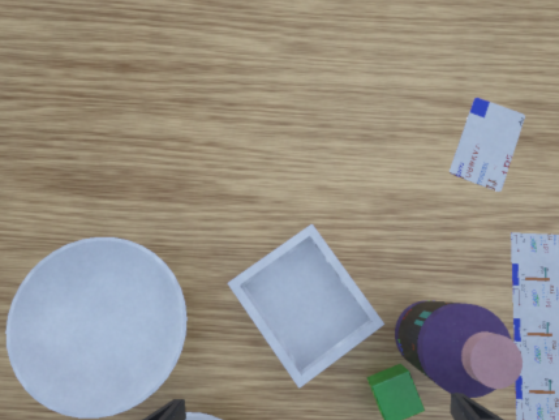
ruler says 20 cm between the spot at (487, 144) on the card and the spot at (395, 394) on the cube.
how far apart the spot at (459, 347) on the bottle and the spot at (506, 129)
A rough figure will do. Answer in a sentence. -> Measured point to point, the spot at (459, 347) on the bottle and the spot at (506, 129) are 19 cm apart.
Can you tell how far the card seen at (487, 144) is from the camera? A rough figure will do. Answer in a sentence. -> Relative to the camera, the card seen at (487, 144) sits at a depth of 27 cm.
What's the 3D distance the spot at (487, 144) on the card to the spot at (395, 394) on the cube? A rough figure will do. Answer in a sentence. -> As the crow flies, the spot at (487, 144) on the card to the spot at (395, 394) on the cube is 20 cm.
